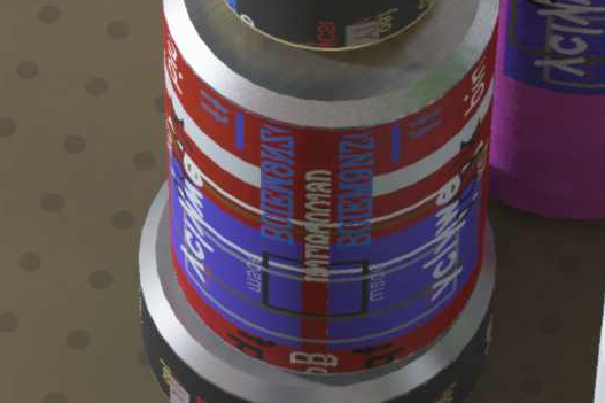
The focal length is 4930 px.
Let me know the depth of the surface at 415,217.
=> Approximately 43.2 inches.
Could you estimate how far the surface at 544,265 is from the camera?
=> Approximately 47.5 inches.
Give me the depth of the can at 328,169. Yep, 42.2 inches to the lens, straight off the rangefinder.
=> 42.2 inches.
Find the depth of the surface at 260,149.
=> Approximately 42.2 inches.
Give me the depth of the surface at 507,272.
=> Approximately 47.5 inches.
